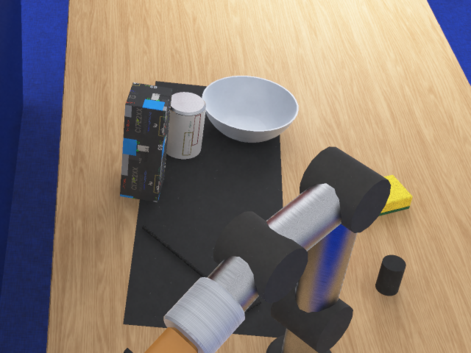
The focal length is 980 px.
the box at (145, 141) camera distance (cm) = 167
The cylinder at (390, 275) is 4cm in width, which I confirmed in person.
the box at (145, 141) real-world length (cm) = 23
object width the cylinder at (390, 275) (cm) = 4
